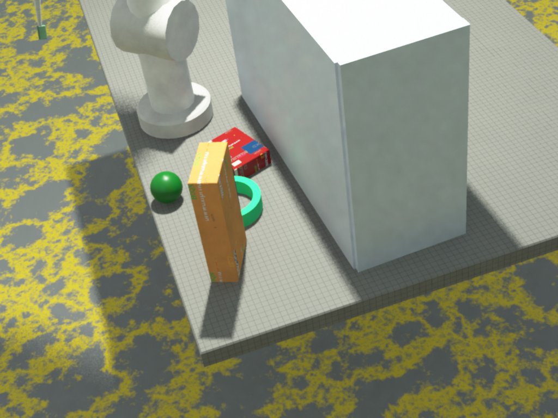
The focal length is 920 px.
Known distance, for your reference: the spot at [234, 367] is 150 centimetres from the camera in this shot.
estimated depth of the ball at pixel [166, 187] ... 101 centimetres
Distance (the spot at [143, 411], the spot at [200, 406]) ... 9 centimetres
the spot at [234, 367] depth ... 150 centimetres
